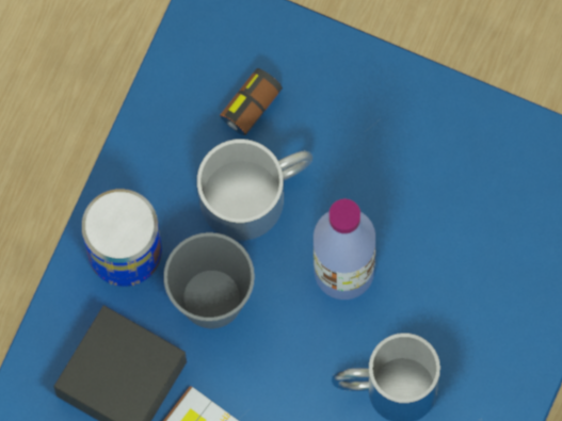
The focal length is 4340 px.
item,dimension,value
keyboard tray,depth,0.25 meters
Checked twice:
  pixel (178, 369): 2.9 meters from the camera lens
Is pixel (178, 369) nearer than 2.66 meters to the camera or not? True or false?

false

